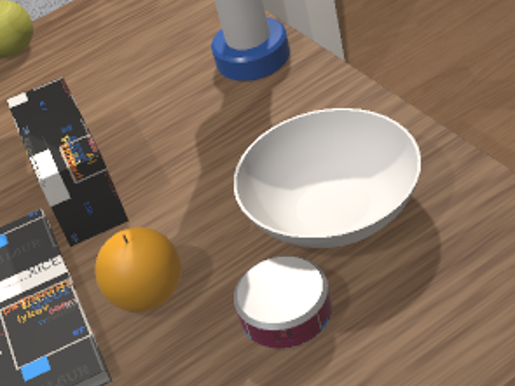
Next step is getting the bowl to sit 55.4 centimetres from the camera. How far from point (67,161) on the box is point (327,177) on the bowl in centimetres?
Close to 26.3 centimetres.
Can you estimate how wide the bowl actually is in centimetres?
Roughly 17.8 centimetres.
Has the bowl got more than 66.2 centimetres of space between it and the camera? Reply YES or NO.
YES.
